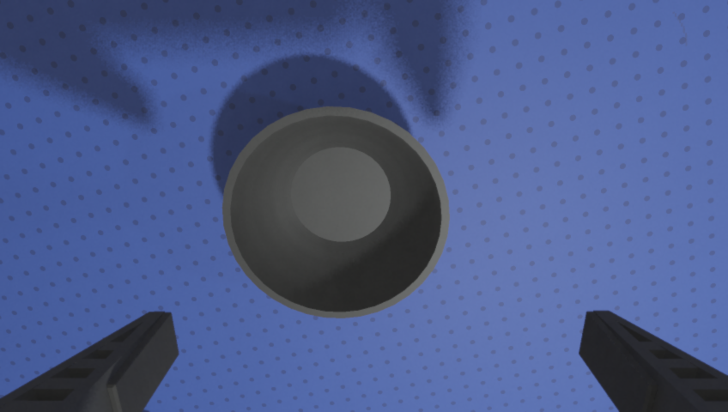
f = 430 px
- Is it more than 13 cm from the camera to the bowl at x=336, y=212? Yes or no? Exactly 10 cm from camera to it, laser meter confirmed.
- No
